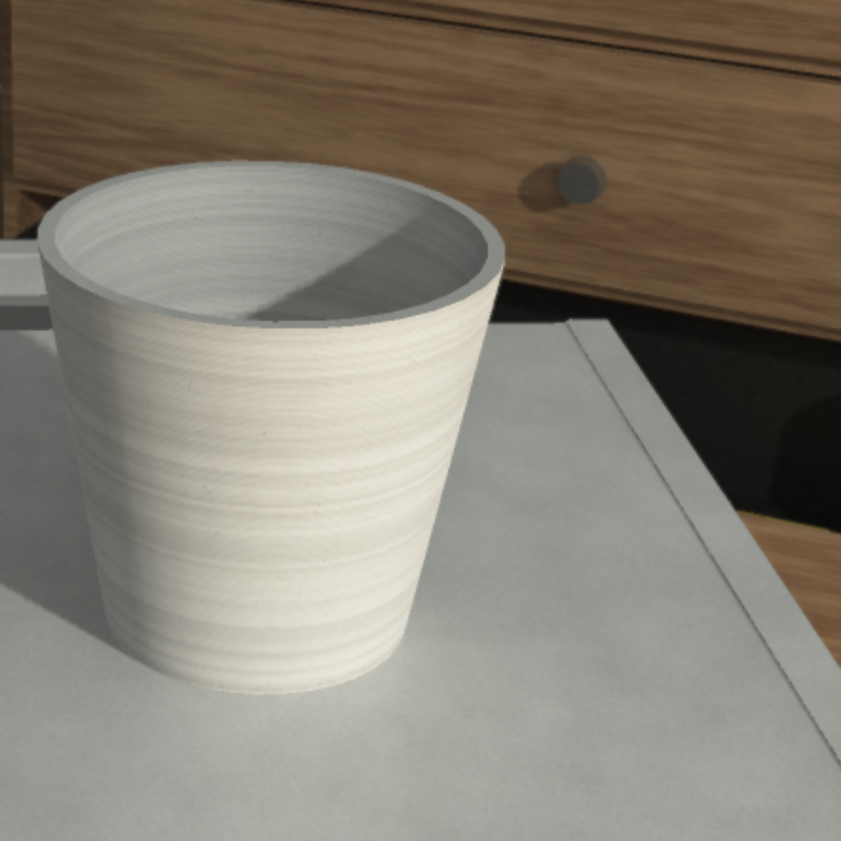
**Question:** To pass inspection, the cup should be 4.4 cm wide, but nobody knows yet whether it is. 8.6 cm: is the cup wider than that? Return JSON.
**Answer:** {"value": false}

